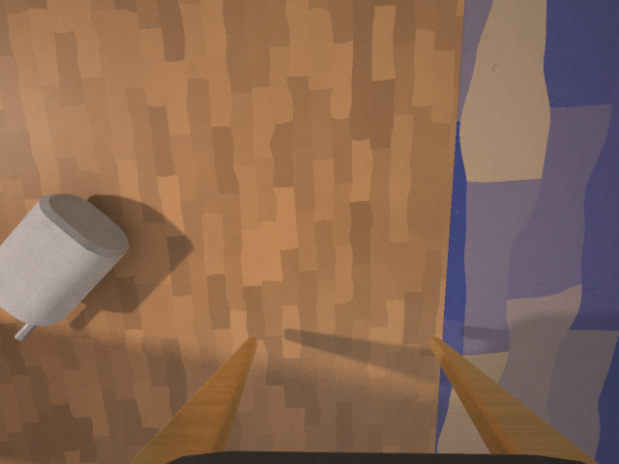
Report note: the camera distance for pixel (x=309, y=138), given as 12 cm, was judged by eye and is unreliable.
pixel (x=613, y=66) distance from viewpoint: 14 cm
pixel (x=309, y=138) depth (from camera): 14 cm
